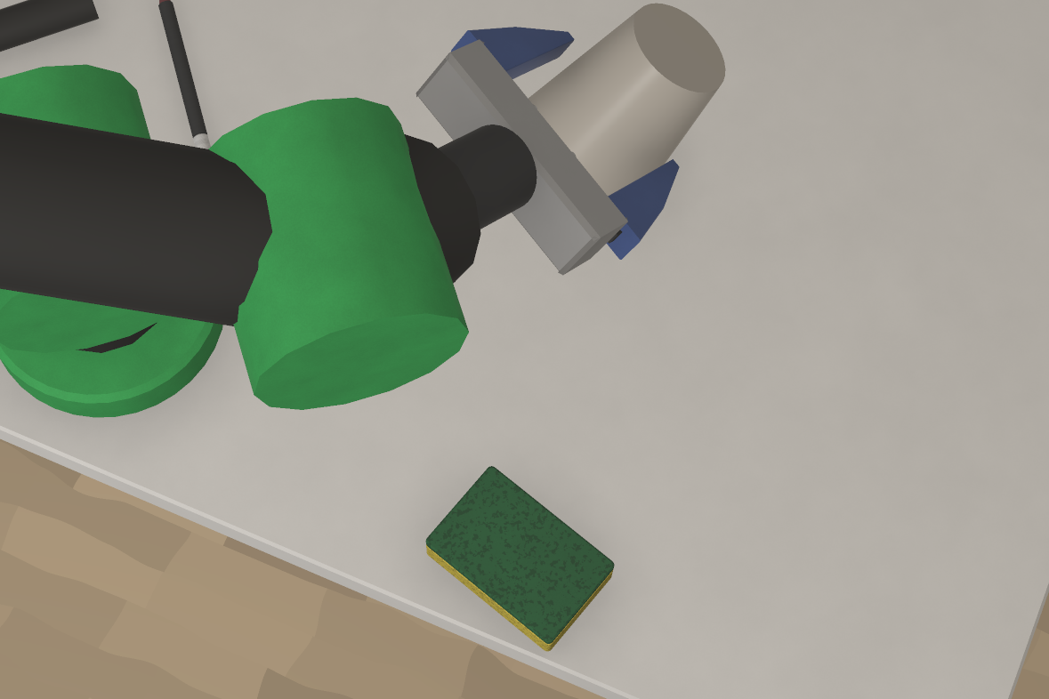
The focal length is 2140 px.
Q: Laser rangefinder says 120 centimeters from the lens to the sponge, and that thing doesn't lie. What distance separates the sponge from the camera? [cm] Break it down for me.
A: Depth = 120.0 cm (from the question)
So the depth is 120.0 cm.
